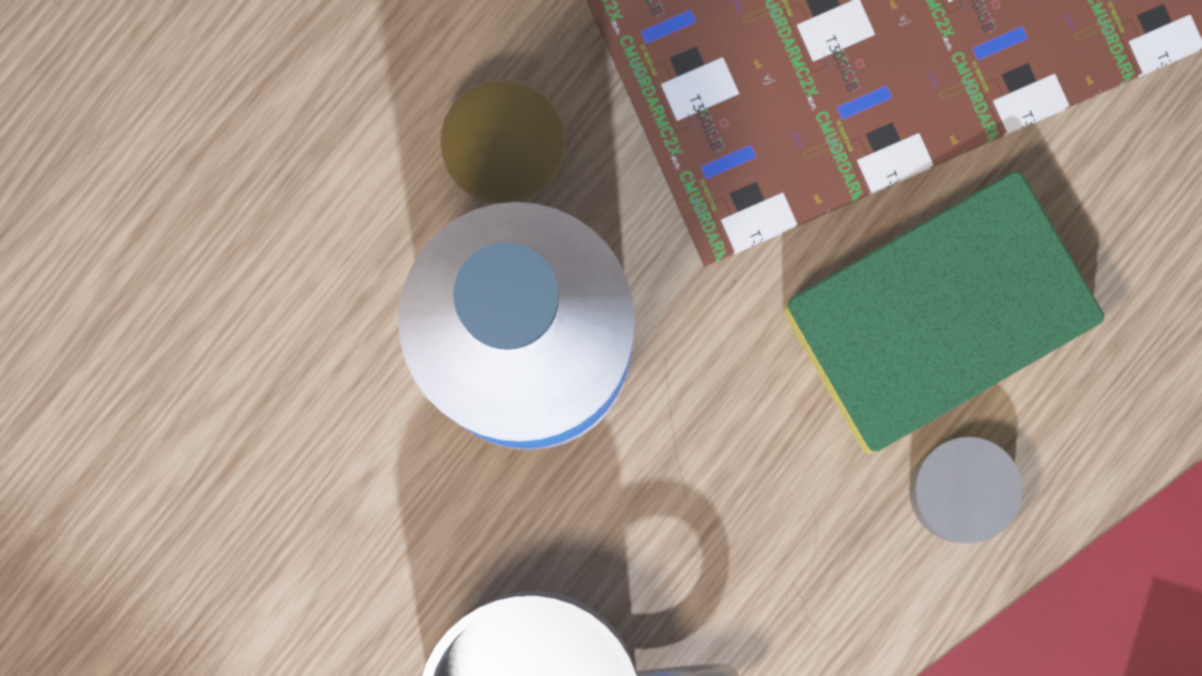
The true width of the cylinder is 0.041 meters.
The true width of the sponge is 0.065 meters.
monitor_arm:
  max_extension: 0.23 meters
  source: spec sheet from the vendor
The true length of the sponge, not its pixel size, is 0.102 meters.
